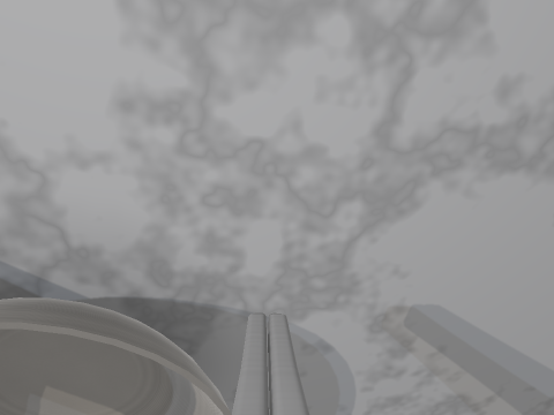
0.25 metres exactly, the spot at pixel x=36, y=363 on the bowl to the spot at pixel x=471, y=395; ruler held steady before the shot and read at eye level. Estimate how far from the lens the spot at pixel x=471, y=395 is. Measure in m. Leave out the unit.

0.26

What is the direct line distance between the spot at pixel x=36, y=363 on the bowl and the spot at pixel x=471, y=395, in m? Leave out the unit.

0.25

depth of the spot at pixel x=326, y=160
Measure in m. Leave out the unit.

0.156

